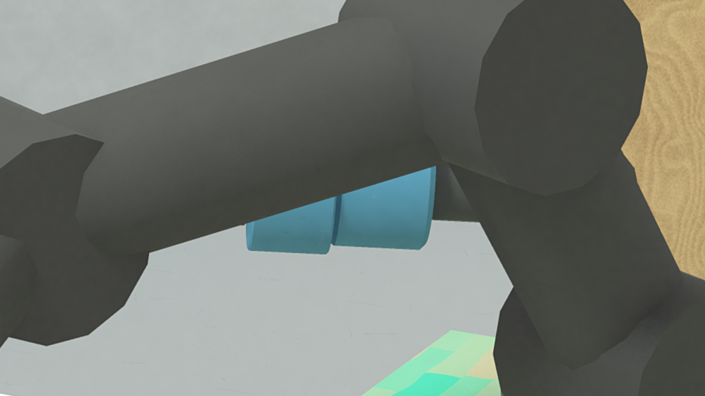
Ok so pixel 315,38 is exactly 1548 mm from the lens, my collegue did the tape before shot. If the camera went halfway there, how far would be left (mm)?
774 mm

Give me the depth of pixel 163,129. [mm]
1538 mm

